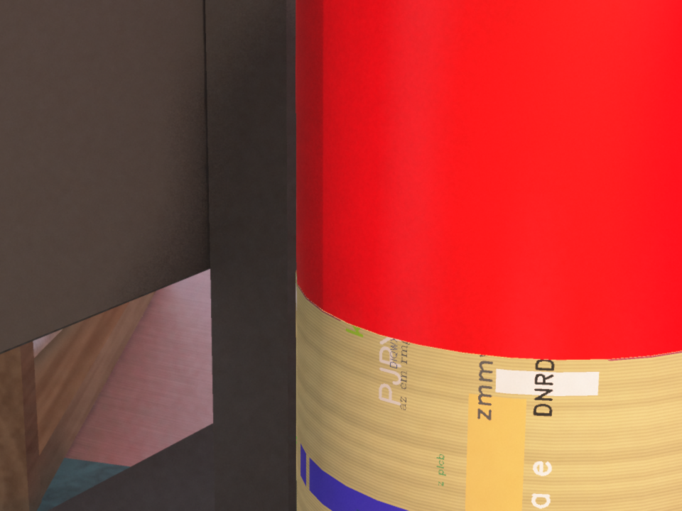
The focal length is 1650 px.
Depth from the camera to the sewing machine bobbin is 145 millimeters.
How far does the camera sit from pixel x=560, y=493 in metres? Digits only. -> 0.267
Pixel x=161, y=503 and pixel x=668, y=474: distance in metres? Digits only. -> 0.295
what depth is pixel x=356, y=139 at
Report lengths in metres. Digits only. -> 0.266
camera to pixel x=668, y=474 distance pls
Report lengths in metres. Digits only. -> 0.271
